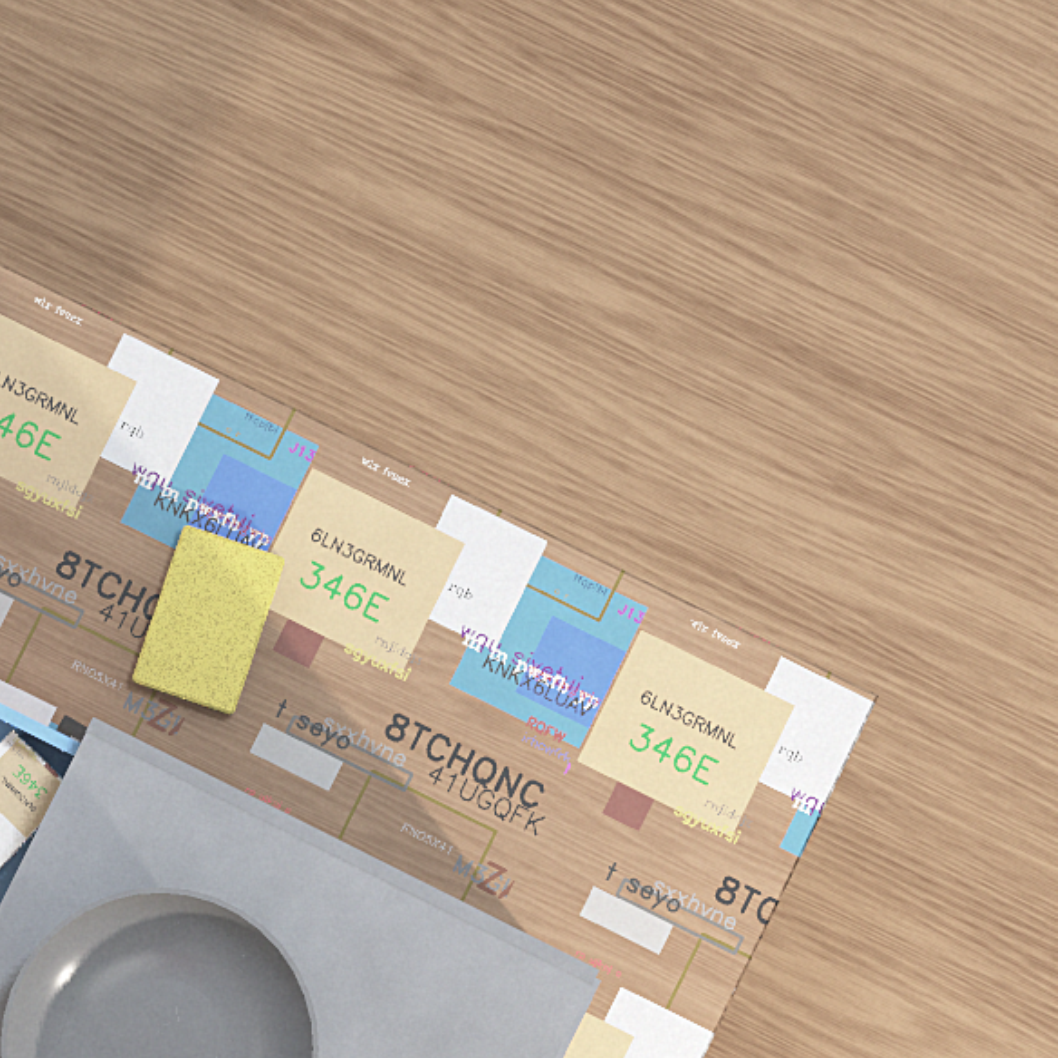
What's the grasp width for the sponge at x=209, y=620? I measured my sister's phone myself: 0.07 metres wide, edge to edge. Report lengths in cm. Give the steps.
Distance ≈ 330.3 cm
Edges: (159, 603), (258, 636)
Apparent size = √((258 − 159)² + (636 − 603)²) = 104 px
Focal length ≈ 5160 px
Physical size = distance × apparent size / focal length = 330.3 × 104 / 5160 = 6.7 cm
